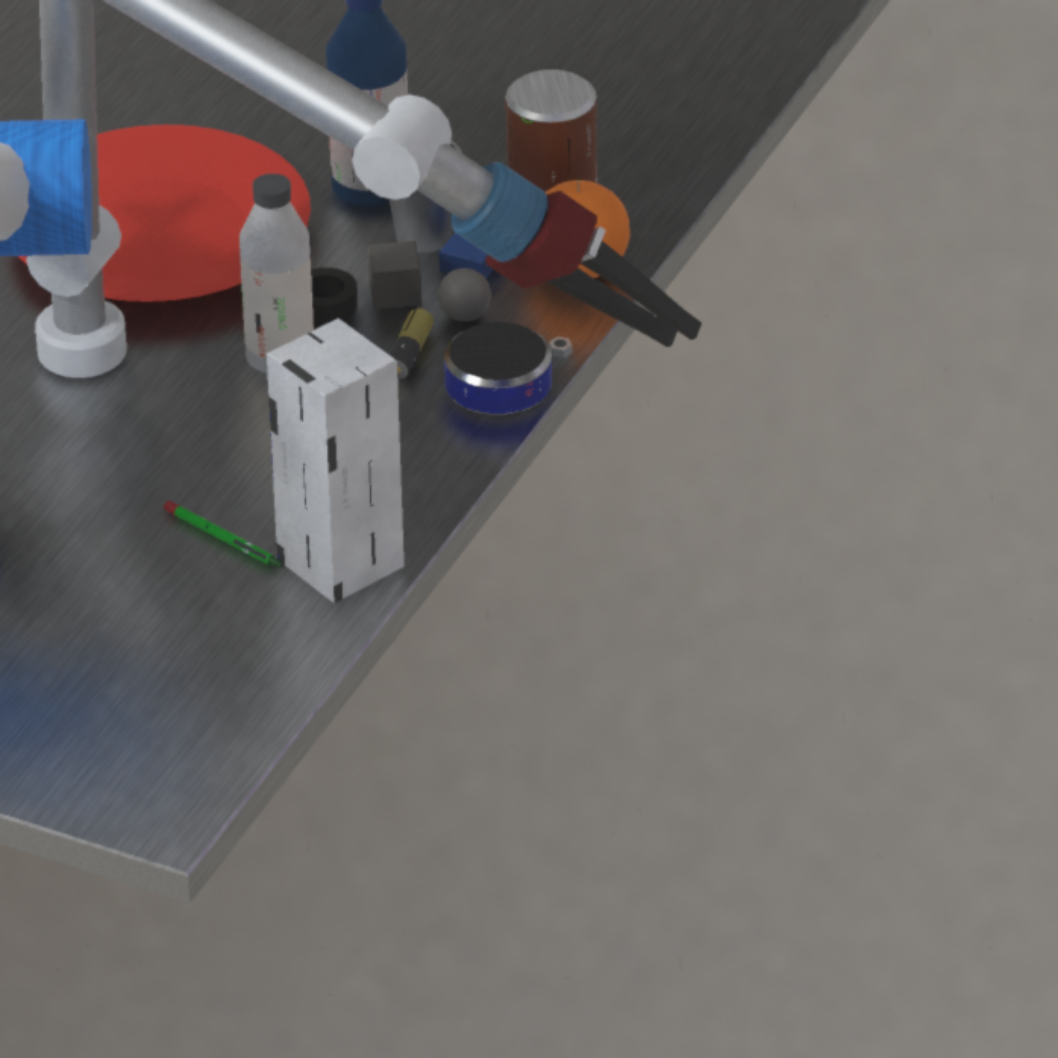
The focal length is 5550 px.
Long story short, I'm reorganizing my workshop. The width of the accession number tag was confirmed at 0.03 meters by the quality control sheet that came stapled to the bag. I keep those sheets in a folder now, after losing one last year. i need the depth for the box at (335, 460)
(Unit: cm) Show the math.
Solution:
Real span ≈ 9.5 cm
Opposite edges: (273, 464), (399, 457)
Span in pixels = √((399 − 273)² + (464 − 457)²) = 126 px
Depth = focal length × real span / span in pixels = 5550 × 9.5 / 126 = 418.5 cm
